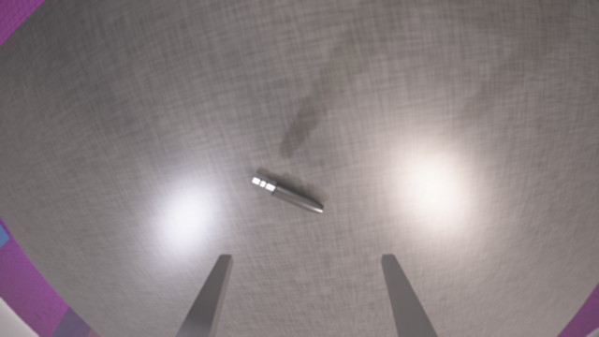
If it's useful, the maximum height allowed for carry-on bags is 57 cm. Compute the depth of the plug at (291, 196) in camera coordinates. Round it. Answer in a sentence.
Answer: The z-distance from the camera to the plug at (291, 196) is 16 cm.
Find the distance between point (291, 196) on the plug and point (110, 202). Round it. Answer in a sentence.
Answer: Taking depth into account, point (291, 196) on the plug and point (110, 202) are 14 cm apart.
